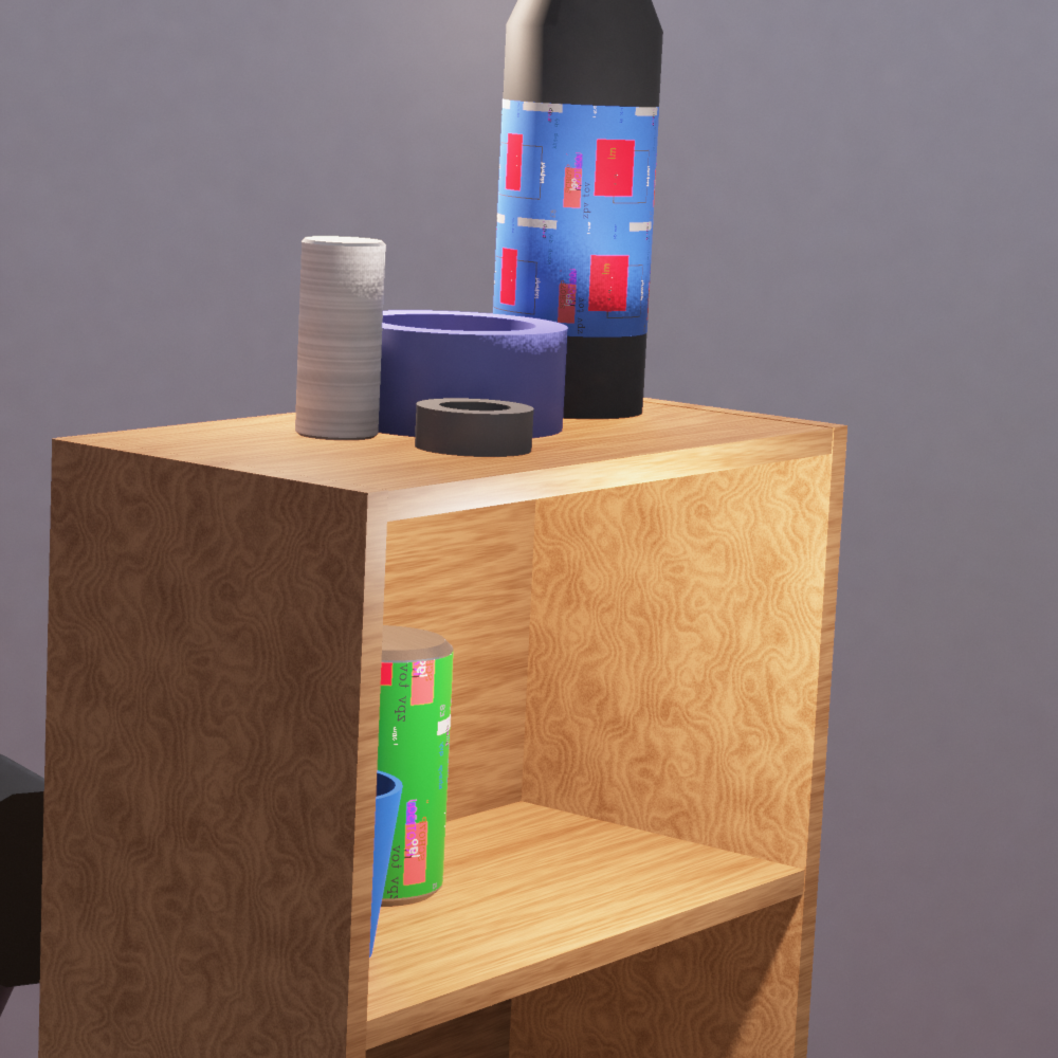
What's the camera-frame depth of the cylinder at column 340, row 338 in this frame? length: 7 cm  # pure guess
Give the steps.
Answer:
True size ≈ 9.0 cm
Opposite edges: (336, 439), (343, 237)
Apparent size = sqrt((343 - 336)^2 + (439 - 237)^2) = 202 px
Focal length ≈ 3080 px
Distance = focal length * true size / apparent size = 3080 * 9.0 / 202 = 137.2 cm
